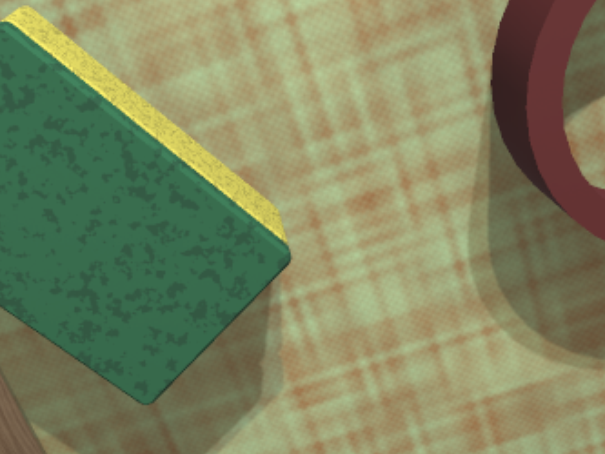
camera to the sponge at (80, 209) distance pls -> approx. 18.5 cm
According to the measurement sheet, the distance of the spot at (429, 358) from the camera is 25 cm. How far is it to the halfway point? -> 12.5 cm
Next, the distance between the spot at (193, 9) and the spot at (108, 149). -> approx. 4.5 cm
